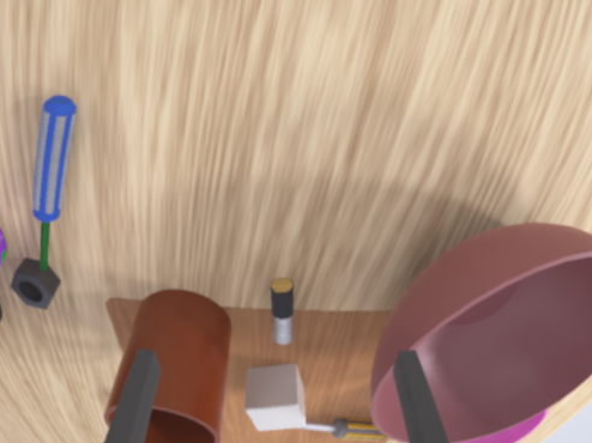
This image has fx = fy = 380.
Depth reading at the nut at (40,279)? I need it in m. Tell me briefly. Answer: Depth: 0.211 meters.
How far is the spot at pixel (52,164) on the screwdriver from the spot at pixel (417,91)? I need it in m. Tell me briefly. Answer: 0.188 meters or so.
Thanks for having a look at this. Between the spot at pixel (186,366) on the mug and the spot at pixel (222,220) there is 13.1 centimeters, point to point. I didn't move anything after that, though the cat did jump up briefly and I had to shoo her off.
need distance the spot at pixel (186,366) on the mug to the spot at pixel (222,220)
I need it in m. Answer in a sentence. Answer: It comes to 0.131 meters.
